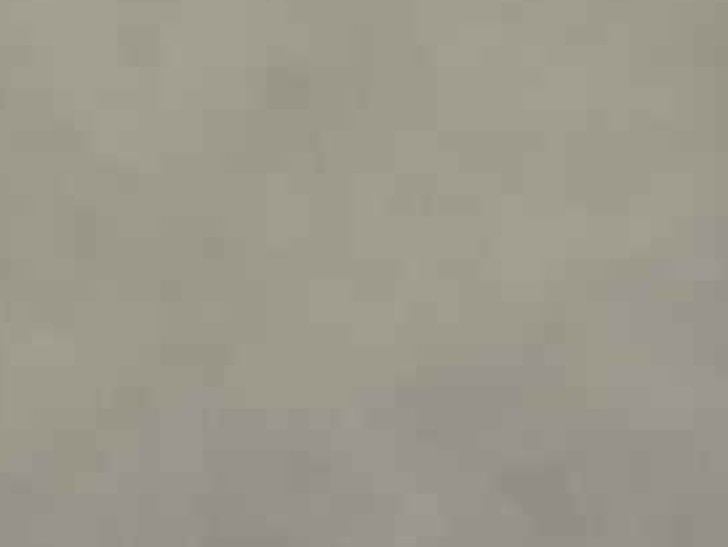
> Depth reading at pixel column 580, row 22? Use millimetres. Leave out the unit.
335
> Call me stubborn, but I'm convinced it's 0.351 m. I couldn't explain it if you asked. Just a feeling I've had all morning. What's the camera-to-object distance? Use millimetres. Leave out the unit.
335
